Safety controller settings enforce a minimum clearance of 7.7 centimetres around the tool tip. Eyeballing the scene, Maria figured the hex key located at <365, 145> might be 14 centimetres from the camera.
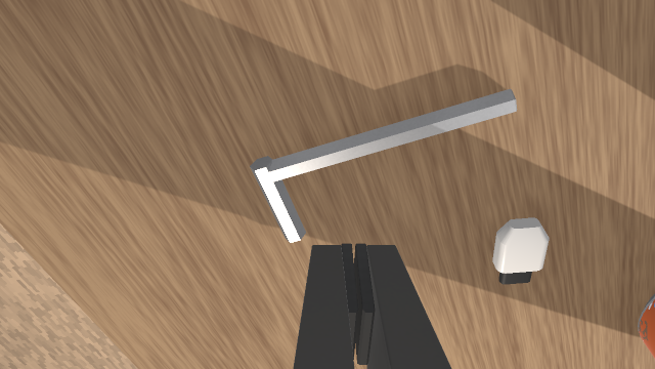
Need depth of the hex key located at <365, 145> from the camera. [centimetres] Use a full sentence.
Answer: The scene depth at the hex key located at <365, 145> is 15.3 centimetres.
